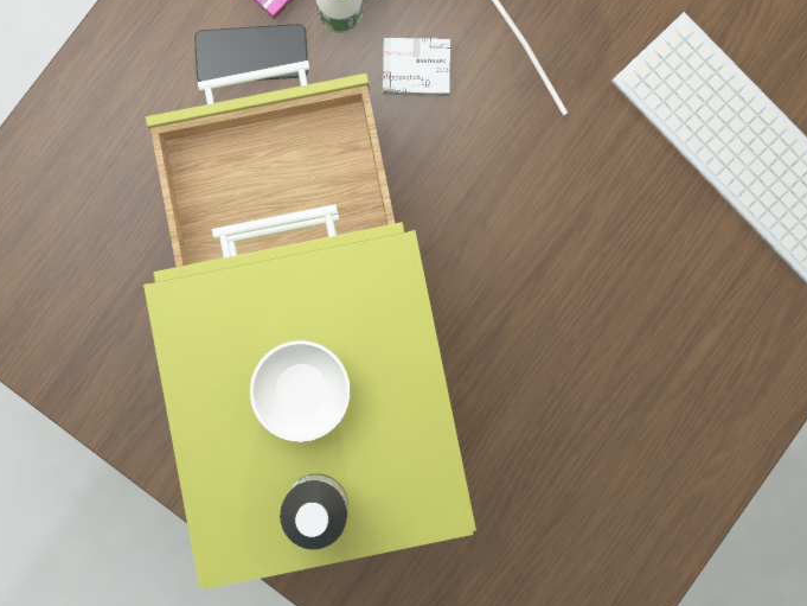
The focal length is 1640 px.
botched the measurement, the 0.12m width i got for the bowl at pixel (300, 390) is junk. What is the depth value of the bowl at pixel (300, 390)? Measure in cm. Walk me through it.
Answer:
Actual size ≈ 9.9 cm
Endpoints: (250, 390), (348, 390)
Size in pixels = 348 - 250 = 98 px
Distance from the camera = focal length × actual size / size in pixels = 1640 × 9.9 / 98 = 165.7 cm
